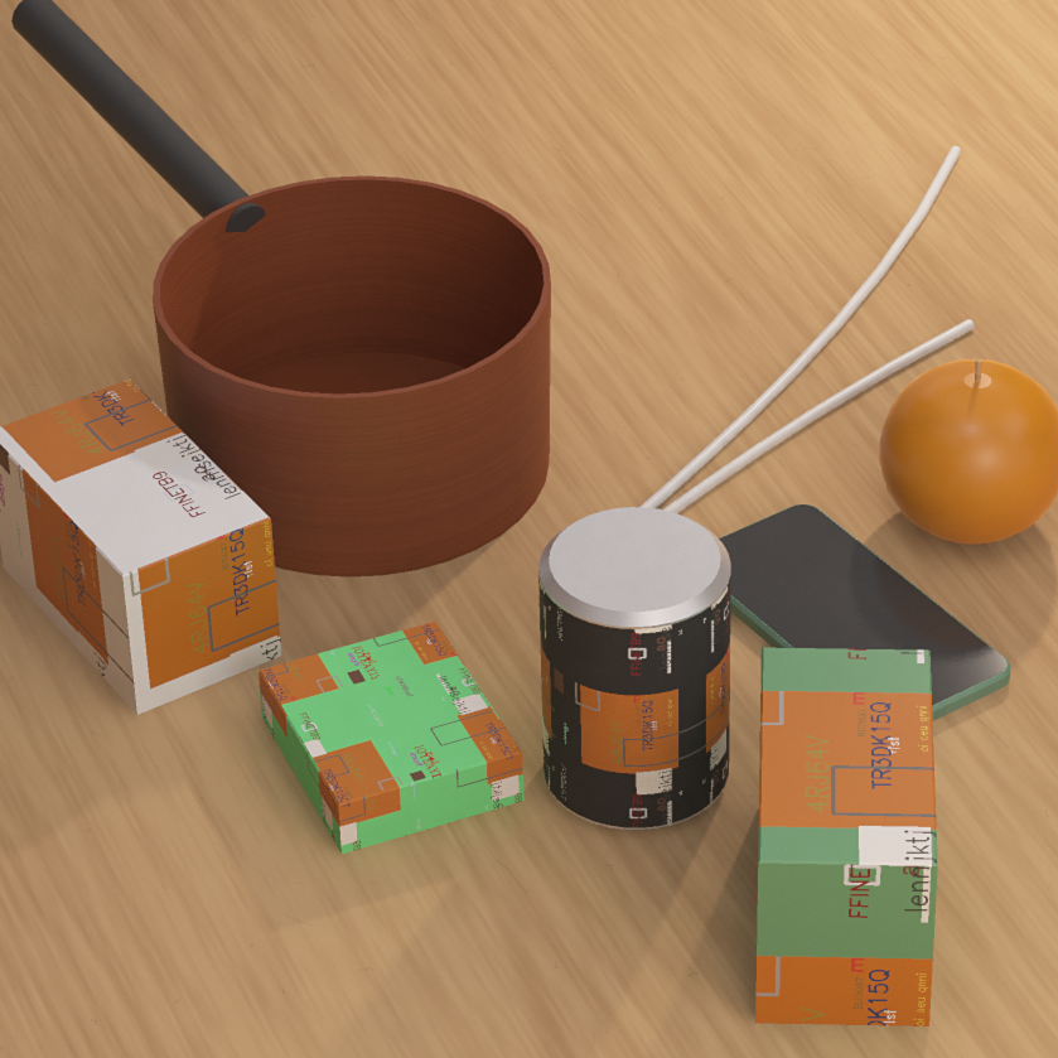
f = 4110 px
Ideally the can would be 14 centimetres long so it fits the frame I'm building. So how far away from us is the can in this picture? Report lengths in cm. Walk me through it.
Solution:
True size ≈ 12.7 cm
Opposite edges: (634, 507), (634, 830)
Size in pixels = 830 - 507 = 323 px
Distance from the camera = focal length × true size / size in pixels = 4110 × 12.7 / 323 = 161.6 cm
